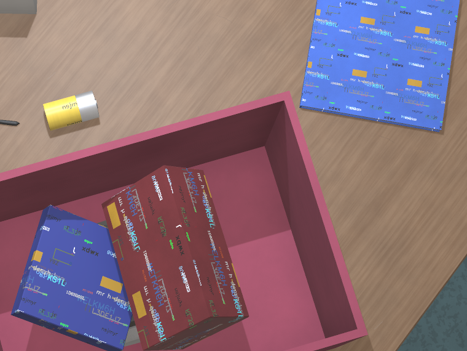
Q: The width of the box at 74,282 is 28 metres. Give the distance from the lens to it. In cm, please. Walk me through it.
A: 28 metres can't be right, so I'll go by the picture.
Physical span ≈ 11.5 cm
Edge pixels: (28, 258), (126, 295)
Apparent span = √((126 - 28)² + (295 - 258)²) = 105 px
Focal length ≈ 1270 px
Depth = focal length · physical span / apparent span = 1270 · 11.5 / 105 = 139.1 cm
